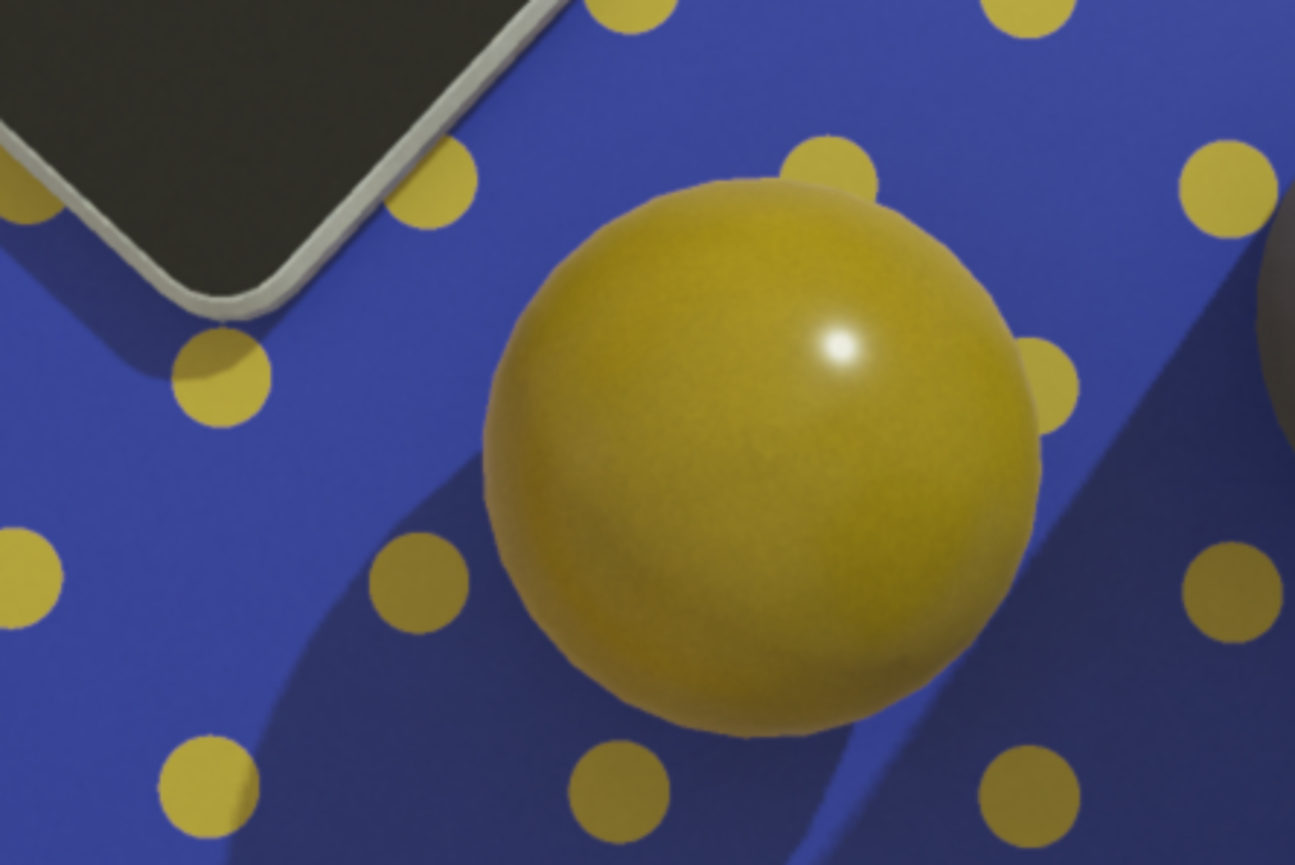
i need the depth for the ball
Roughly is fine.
around 26 centimetres
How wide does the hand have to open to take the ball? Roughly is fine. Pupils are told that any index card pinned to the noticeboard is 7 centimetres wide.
around 5 centimetres
